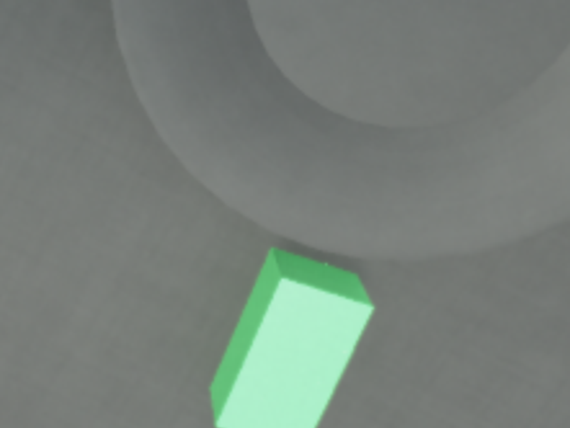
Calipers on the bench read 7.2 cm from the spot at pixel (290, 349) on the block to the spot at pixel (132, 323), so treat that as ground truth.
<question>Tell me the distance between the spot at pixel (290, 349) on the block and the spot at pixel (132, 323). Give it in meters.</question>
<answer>0.072m</answer>
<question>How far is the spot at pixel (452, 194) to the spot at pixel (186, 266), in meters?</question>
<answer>0.114m</answer>
